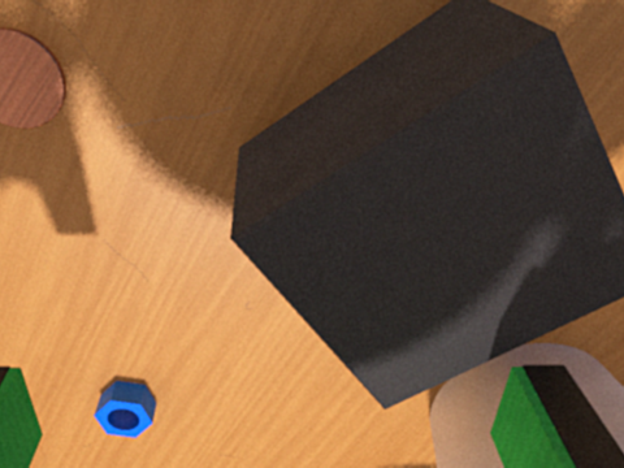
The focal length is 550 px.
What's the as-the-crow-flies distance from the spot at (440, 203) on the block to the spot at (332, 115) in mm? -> Approx. 31 mm
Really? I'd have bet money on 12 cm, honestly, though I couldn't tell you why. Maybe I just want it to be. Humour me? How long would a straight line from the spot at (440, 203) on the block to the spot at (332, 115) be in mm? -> Approx. 31 mm
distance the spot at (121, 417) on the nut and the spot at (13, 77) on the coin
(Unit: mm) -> Approx. 112 mm
